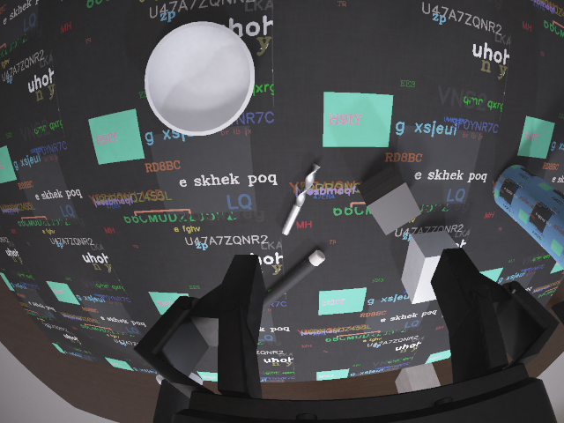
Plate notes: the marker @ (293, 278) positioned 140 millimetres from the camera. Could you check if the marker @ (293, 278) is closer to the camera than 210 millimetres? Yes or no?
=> Yes
